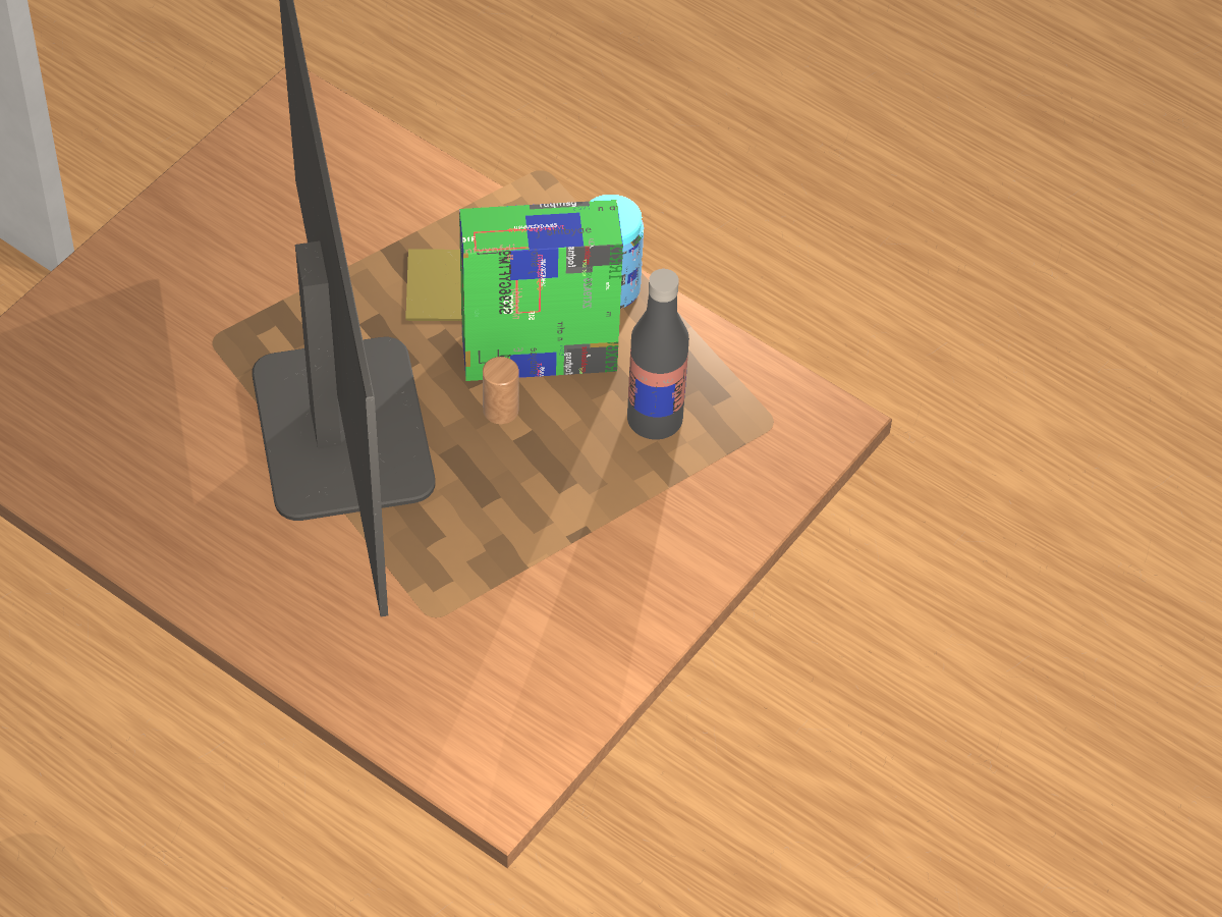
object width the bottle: 0.06 metres
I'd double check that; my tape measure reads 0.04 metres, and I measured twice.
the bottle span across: 0.04 metres
